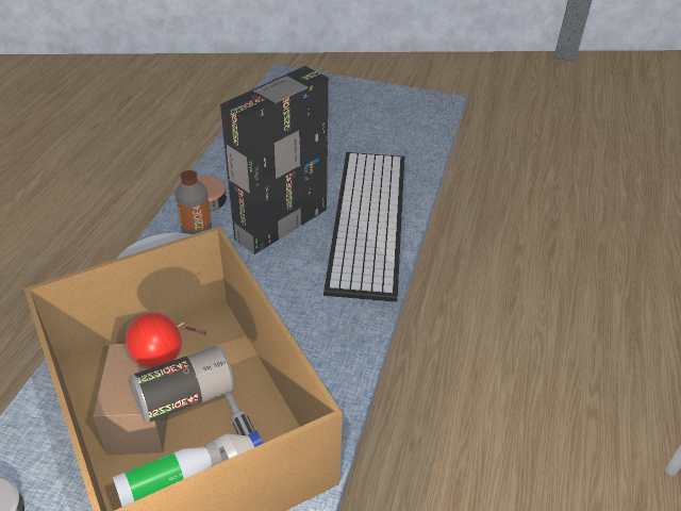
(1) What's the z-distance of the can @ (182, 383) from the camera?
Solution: The camera is 90.6 cm from the can @ (182, 383).
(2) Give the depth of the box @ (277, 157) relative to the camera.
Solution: 122.4 cm from the camera.
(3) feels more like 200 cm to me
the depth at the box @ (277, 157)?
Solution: The box @ (277, 157) sits about 122.4 cm away.
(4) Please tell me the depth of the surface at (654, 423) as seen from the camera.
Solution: Approximately 184.3 cm.
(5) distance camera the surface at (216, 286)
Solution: The surface at (216, 286) sits about 118.5 cm away.
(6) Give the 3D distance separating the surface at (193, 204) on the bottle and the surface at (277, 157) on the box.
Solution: I get 19.5 cm.
